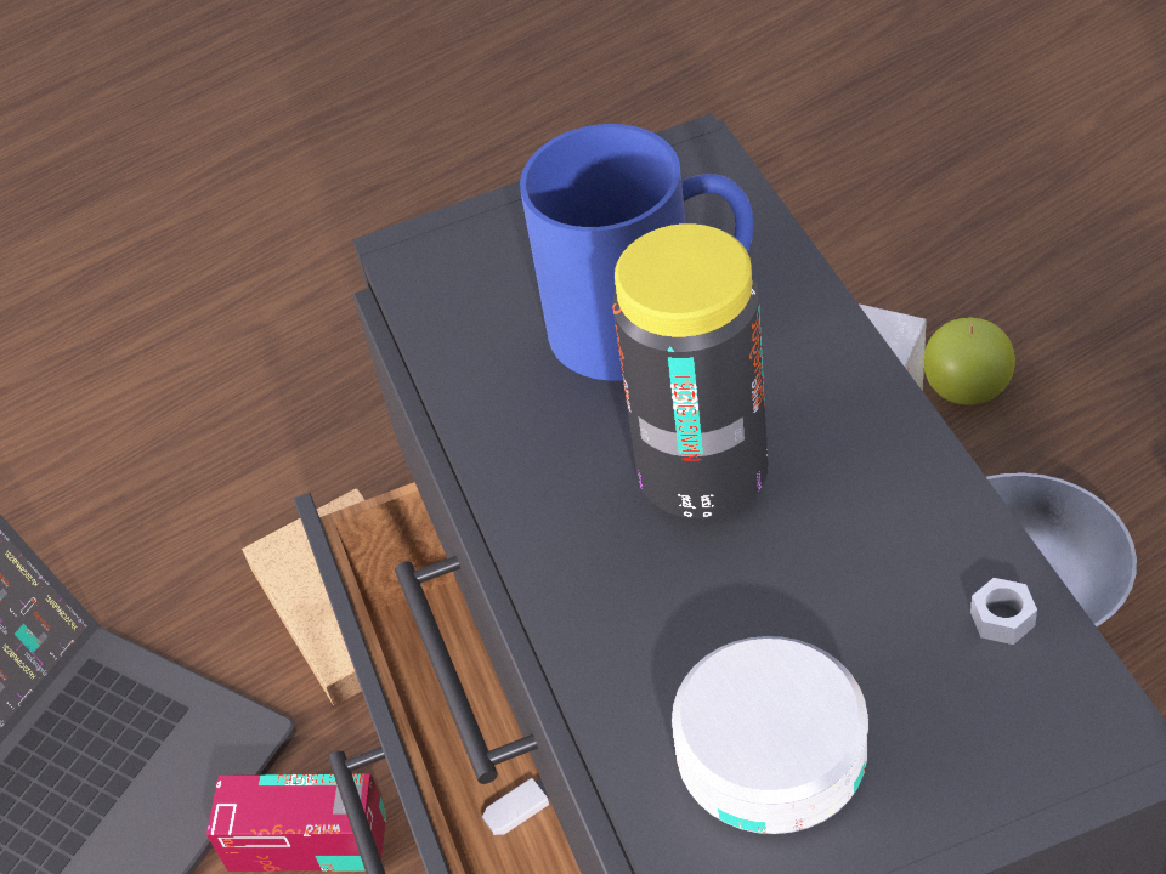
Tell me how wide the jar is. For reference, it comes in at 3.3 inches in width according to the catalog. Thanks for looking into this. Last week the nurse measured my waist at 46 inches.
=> 3.3 inches, going by the figure you gave.
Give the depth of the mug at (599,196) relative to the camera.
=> Depth: 48.4 inches.
